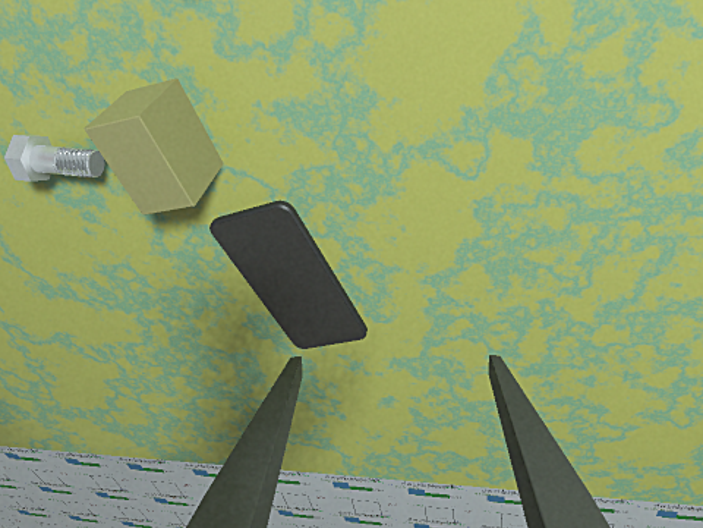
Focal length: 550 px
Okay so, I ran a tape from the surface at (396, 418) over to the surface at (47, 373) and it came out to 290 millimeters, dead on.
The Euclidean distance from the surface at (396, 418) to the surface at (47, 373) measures 290 millimeters.
